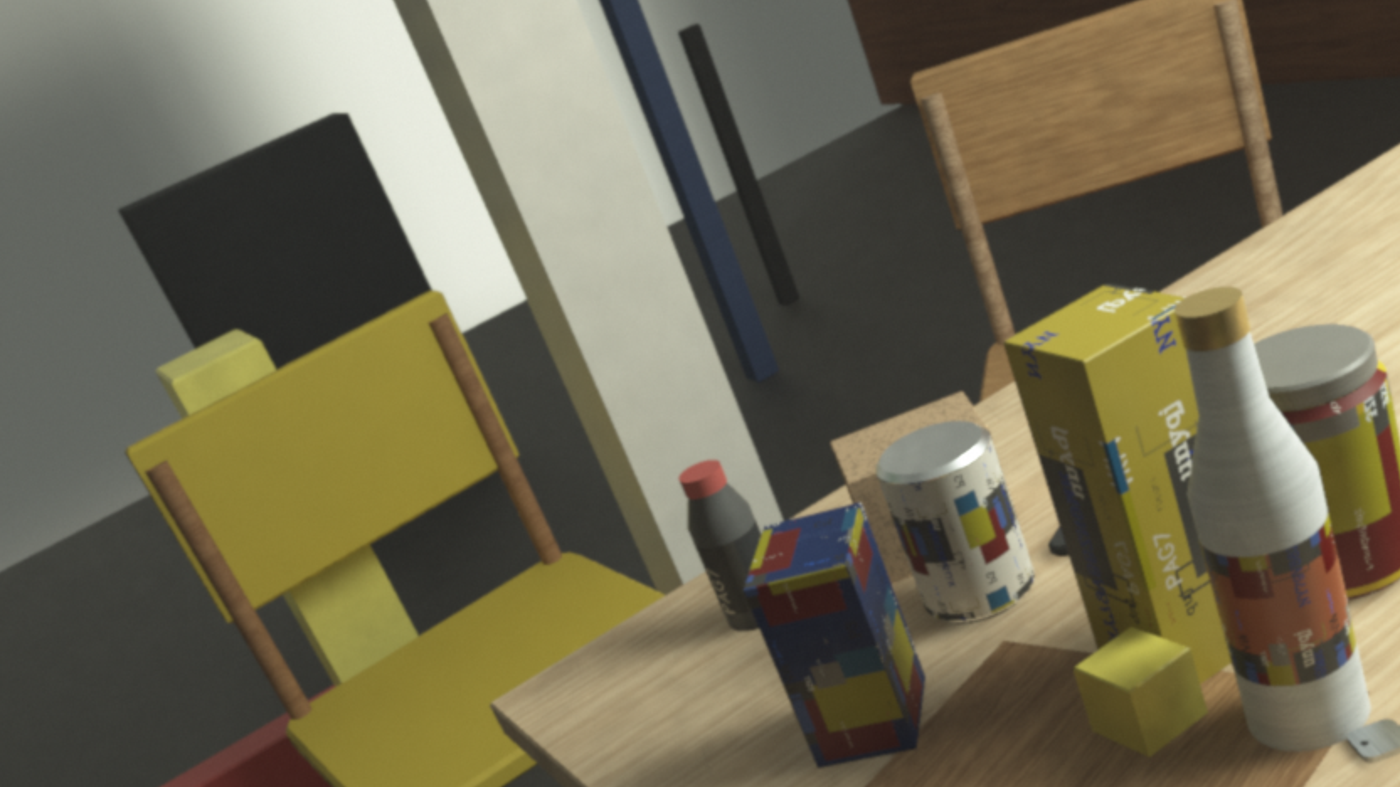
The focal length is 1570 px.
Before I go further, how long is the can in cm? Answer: Around 13 centimetres, longest side.
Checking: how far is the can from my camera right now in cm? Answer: Maybe 95 centimetres.
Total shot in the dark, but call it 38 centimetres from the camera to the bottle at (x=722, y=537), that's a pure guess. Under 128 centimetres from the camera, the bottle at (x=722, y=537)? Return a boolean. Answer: True
